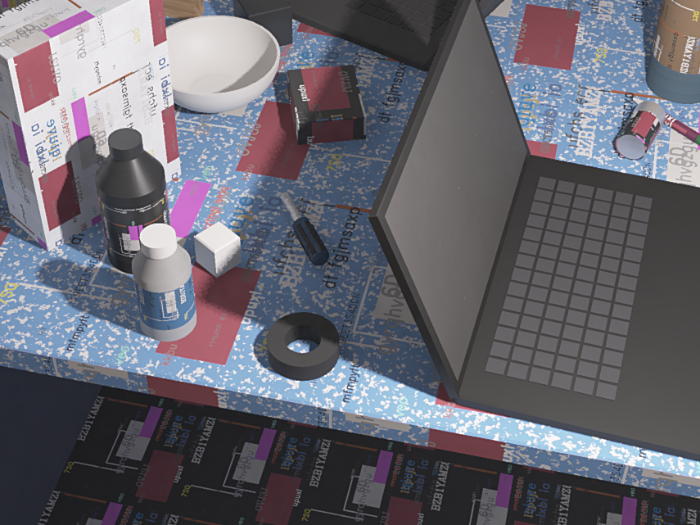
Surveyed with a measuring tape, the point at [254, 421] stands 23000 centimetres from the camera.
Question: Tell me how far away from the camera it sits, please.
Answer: It looks closer to 225.2 centimetres, so I'd double-check that 23000 centimetres.

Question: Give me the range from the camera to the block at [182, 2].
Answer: approx. 147.1 centimetres

